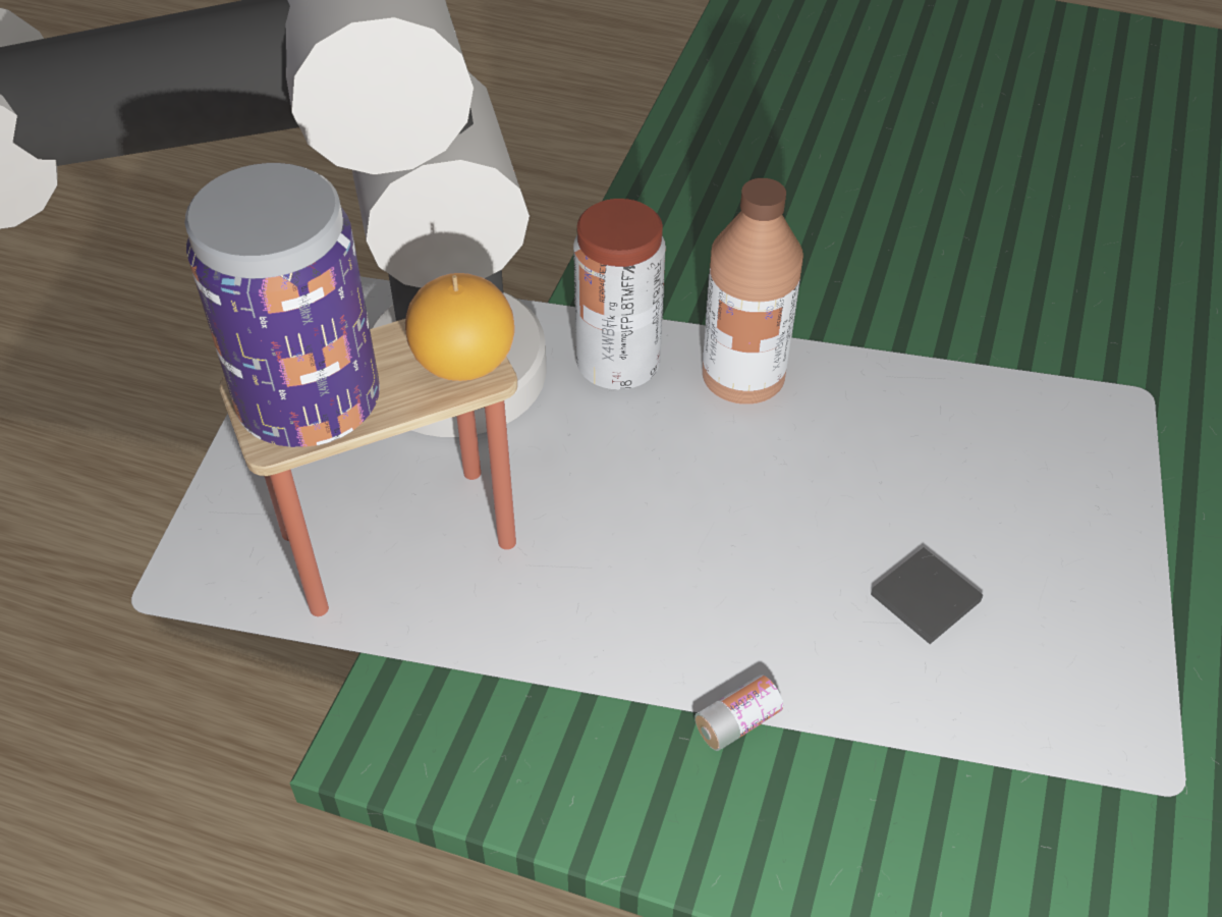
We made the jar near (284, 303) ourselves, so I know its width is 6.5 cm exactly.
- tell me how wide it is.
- 6.5 cm
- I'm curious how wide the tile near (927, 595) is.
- 4.1 cm
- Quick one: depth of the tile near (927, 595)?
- 70.2 cm
